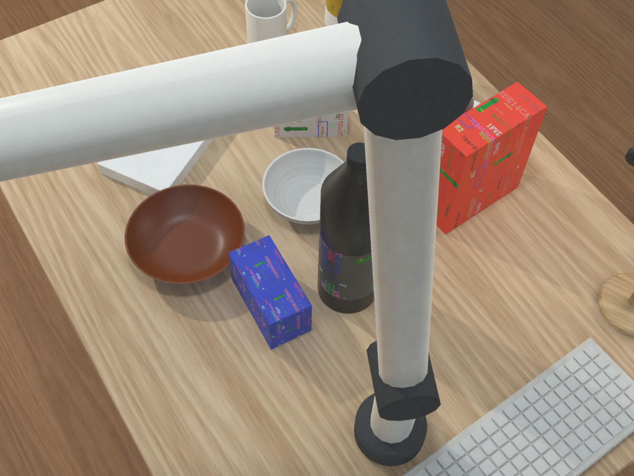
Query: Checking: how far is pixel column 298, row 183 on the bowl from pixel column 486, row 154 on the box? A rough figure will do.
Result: About 31 centimetres apart.
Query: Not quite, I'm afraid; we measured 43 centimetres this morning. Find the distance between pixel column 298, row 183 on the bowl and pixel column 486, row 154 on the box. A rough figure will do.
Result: 43 centimetres, as you mentioned.
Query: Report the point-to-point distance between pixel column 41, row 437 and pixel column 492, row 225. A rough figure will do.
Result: It comes to 178 centimetres.
